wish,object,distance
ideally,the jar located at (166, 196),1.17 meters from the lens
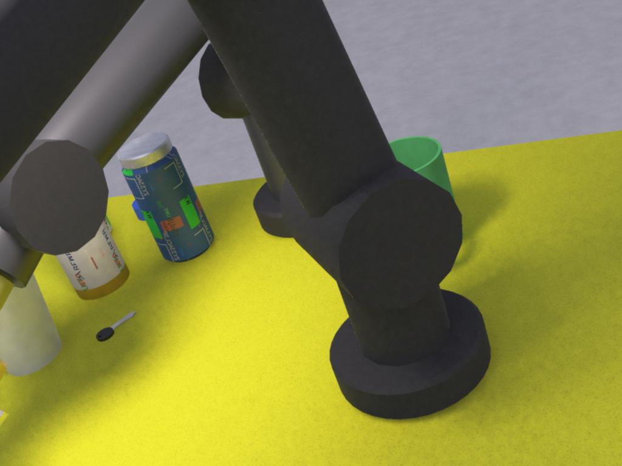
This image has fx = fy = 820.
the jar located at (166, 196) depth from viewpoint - 0.927 meters
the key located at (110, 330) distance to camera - 0.894 meters
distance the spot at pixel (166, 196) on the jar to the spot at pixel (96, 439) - 0.29 meters
